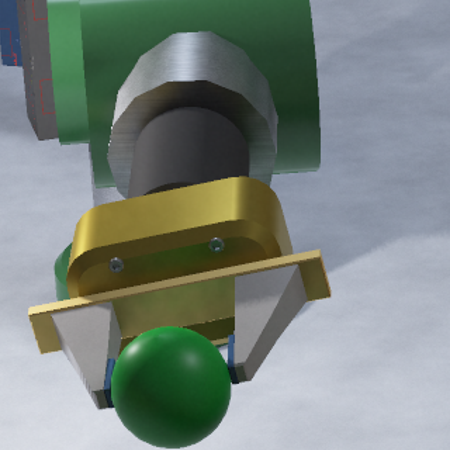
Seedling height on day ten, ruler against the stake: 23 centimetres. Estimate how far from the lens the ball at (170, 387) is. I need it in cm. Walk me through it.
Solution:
Actual size ≈ 3.6 cm
Endpoints: (128, 345), (213, 429)
Size in the image = √((213 − 128)² + (429 − 345)²) = 120 px
Focal length ≈ 2530 px
Depth = focal length × actual size / size in the image = 2530 × 3.6 / 120 = 75.9 cm
